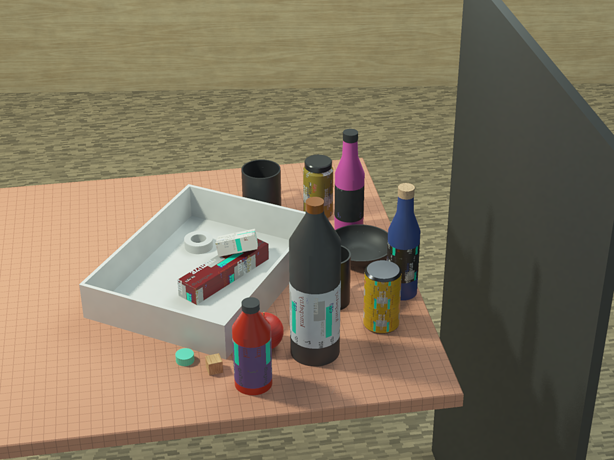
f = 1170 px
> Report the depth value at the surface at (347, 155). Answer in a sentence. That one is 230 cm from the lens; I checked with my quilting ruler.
The z-distance from the camera to the surface at (347, 155) is 230 cm.
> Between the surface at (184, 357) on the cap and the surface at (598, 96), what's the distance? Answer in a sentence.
From the surface at (184, 357) on the cap to the surface at (598, 96) it is 349 cm.
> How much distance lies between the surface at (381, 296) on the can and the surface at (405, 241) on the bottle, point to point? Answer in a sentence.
Between the surface at (381, 296) on the can and the surface at (405, 241) on the bottle, the distance is 13 cm.
